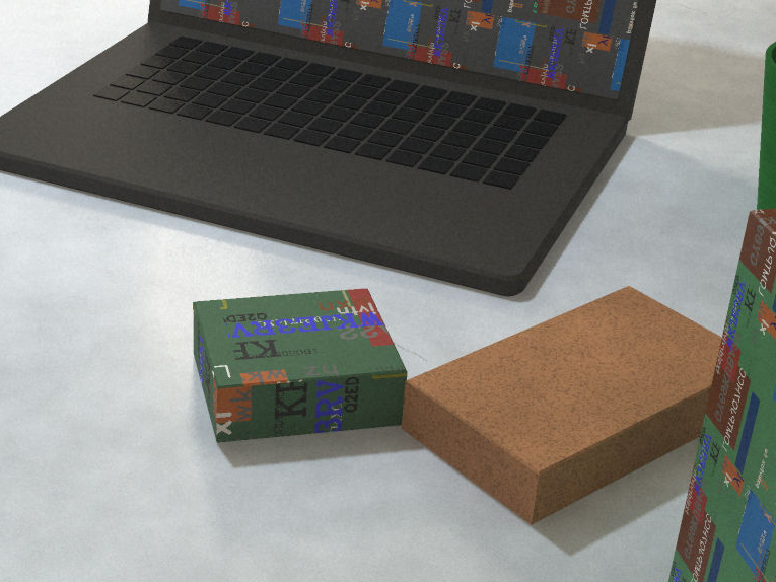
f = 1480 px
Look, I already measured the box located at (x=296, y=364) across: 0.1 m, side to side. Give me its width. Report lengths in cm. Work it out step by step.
Actual size = 10.0 cm (as stated)
Answer: 10.0 cm
